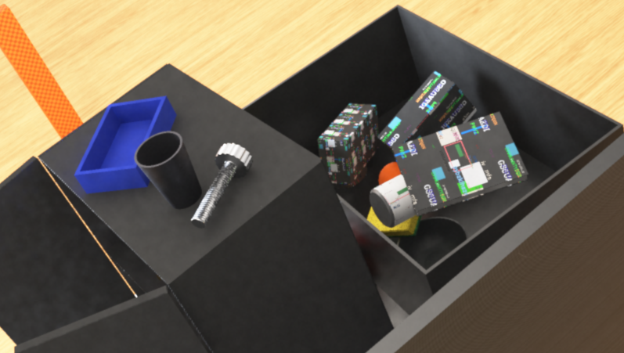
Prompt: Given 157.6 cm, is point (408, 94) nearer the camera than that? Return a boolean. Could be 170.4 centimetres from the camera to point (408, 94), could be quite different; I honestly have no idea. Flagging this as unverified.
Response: False.

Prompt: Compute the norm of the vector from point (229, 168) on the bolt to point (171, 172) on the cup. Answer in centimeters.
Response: 7.9

